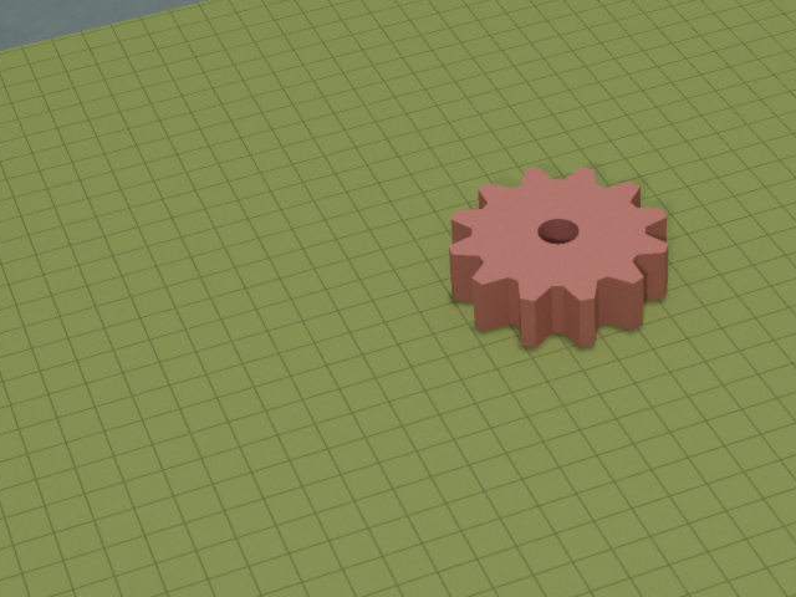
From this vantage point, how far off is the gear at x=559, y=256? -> 45 centimeters
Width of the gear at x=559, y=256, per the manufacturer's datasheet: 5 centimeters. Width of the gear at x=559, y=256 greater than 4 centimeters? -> yes
